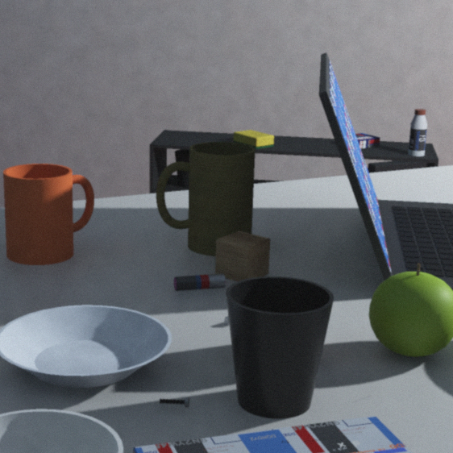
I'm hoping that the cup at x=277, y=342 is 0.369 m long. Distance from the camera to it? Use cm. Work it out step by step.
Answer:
True span ≈ 10.8 cm
Edges: (279, 276), (279, 418)
Span in the image = 418 − 276 = 142 px
Focal length ≈ 960 px
Depth = focal length × true span / span in the image = 960 × 10.8 / 142 = 73.0 cm
